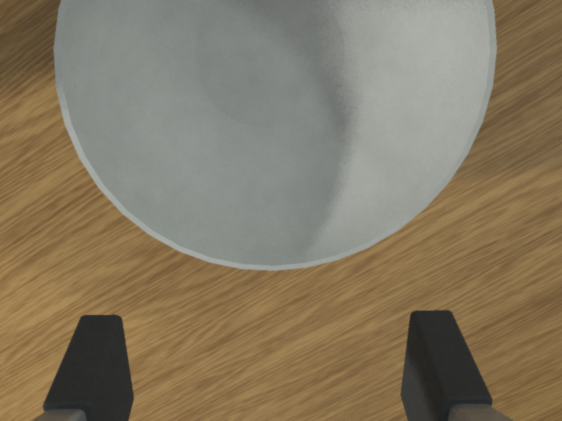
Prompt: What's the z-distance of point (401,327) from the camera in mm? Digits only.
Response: 412

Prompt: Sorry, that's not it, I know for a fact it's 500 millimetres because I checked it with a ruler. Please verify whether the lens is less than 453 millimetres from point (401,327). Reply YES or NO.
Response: NO.

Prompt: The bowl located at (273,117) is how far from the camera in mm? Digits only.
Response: 401

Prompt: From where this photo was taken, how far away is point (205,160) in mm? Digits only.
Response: 398

